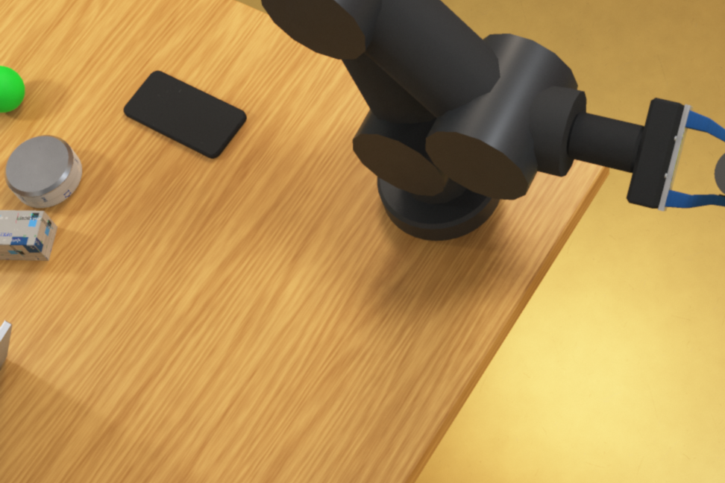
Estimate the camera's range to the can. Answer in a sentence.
It's roughly 5 ft from the lens.
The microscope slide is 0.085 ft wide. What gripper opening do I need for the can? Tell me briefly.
Something like 0.3 ft.
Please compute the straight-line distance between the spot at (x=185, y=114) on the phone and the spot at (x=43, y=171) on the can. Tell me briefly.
Looks like 0.6 ft.
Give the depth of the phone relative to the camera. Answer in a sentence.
The camera is 5.1 ft from the phone.
